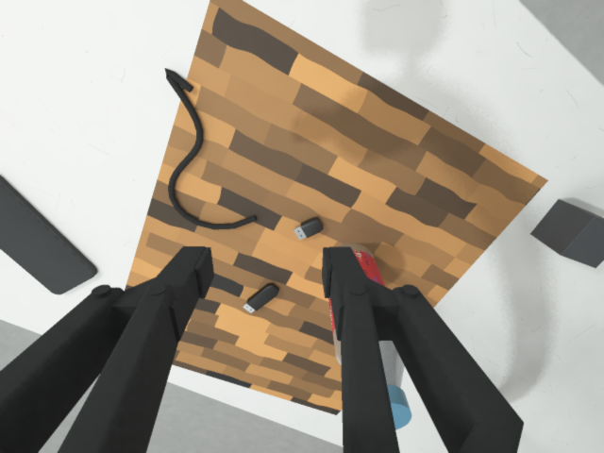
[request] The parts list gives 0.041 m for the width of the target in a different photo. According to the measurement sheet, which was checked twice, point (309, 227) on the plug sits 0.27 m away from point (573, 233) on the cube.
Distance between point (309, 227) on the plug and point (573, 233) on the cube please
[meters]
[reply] 0.27 m.
